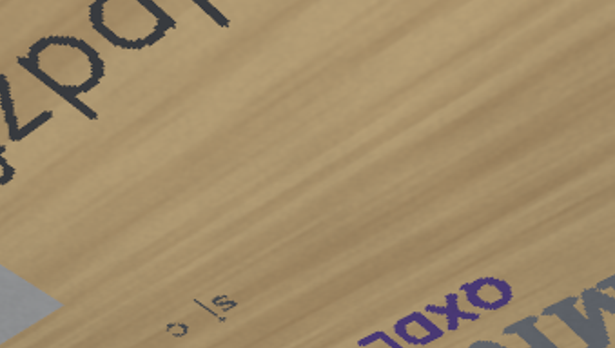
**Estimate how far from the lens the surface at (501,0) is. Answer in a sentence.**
The depth of the surface at (501,0) is 8.7 centimetres.

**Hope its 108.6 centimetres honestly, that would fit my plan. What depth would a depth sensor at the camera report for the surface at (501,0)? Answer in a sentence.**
The camera sees the surface at (501,0) at a depth of 8.7 centimetres.

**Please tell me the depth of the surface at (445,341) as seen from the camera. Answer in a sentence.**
Seen from the camera, the surface at (445,341) lies at a depth of 12 centimetres.

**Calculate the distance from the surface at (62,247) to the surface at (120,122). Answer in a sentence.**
The Euclidean distance from the surface at (62,247) to the surface at (120,122) measures 1.9 centimetres.

